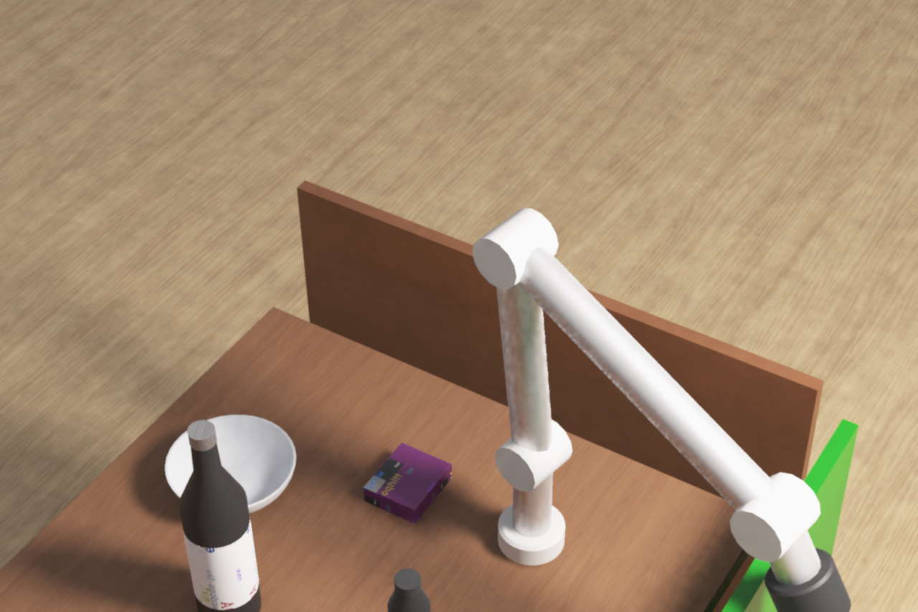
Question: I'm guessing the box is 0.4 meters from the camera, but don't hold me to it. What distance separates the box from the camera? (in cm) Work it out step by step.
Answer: Actual size: about 8.1 cm
Edges: (383, 463), (432, 501)
Size in the image = sqrt((432 - 383)^2 + (501 - 463)^2) = 62 px
Focal length: about 1710 px
Distance from the camera = focal length * actual size / size in the image = 1710 * 8.1 / 62 = 223.4 cm
